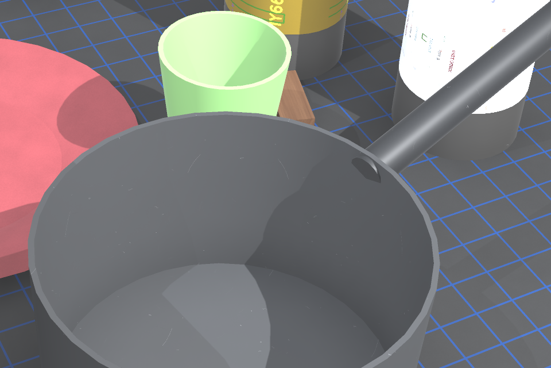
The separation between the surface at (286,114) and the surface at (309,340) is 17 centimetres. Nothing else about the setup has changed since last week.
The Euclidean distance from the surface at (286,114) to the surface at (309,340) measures 17 centimetres.
